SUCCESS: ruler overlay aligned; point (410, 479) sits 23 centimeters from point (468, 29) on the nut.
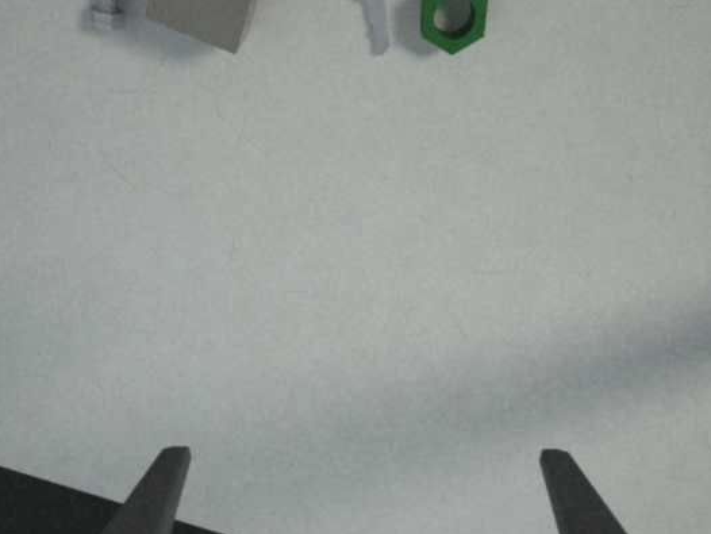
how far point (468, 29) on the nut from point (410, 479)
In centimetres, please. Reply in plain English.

I get 23 centimeters.

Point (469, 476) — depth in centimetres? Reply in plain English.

32.4 centimeters from the camera.

